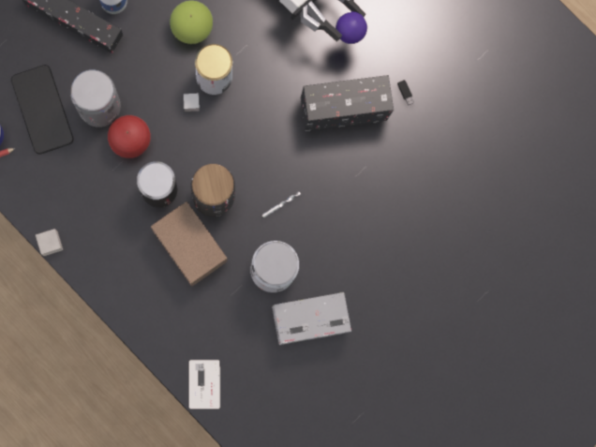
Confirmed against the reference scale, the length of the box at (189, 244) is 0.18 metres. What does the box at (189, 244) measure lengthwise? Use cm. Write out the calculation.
Real span = 18.0 cm (given)
No estimate is needed, so the answer is 18.0 cm.
